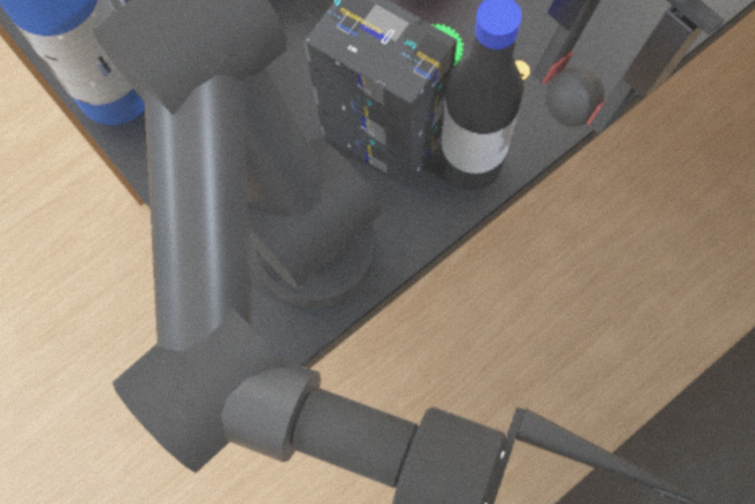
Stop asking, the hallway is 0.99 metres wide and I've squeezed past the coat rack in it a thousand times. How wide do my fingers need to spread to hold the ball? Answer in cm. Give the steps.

Depth ~ 59.2 cm
Opposite edges: (552, 78), (593, 111)
Size in the image = sqrt((593 - 552)**2 + (111 - 78)**2) = 53 px
Focal length ~ 820 px
Real size = depth * size in the image / focal length = 59.2 * 53 / 820 = 3.8 cm
